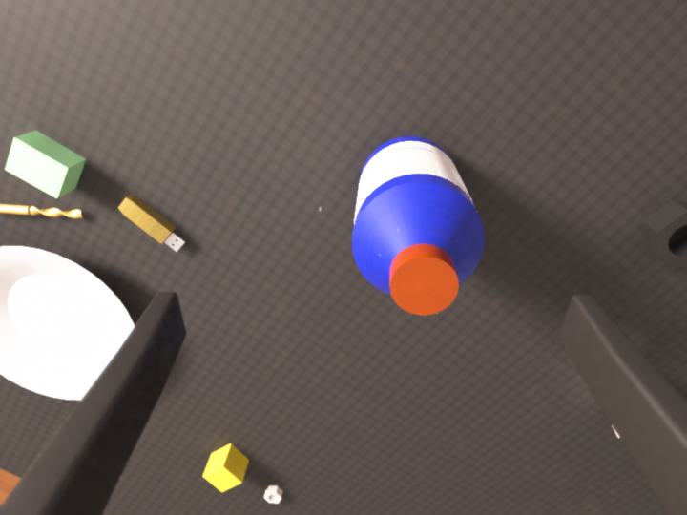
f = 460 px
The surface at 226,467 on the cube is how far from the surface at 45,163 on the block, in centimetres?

I get 31 centimetres.

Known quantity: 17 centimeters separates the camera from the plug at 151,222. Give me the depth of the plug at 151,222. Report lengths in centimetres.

The depth is 17 centimetres.

